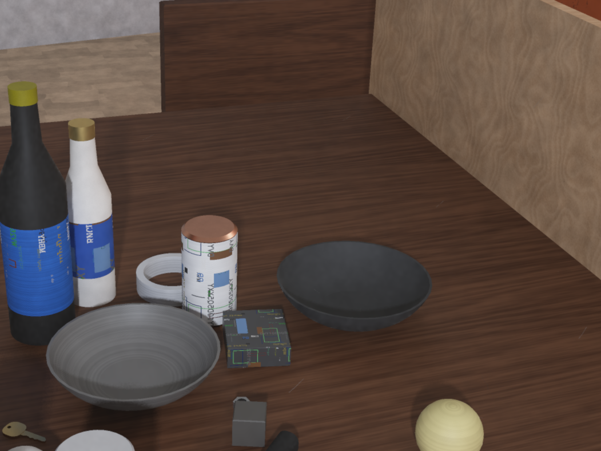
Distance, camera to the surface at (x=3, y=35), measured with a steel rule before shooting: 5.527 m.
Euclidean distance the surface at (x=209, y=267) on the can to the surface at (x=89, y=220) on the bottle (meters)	0.211
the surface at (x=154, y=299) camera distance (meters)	1.667
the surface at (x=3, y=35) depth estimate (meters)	5.527
